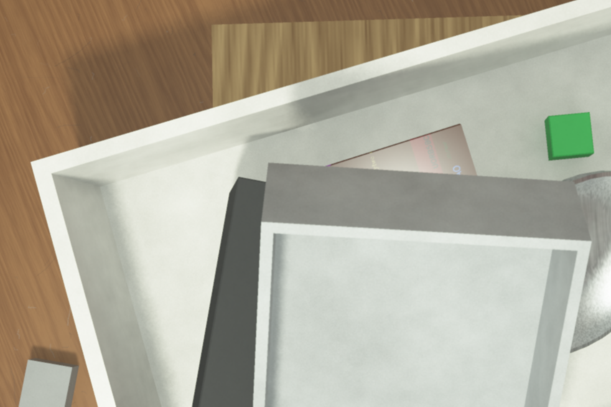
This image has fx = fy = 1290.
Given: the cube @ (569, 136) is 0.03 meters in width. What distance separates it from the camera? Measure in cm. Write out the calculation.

Real size = 3.0 cm (as stated)
Endpoints: (546, 138), (592, 133)
Apparent size = √((592 - 546)² + (138 - 133)²) = 46 px
Depth = focal length × real size / apparent size = 1290 × 3.0 / 46 = 84.1 cm
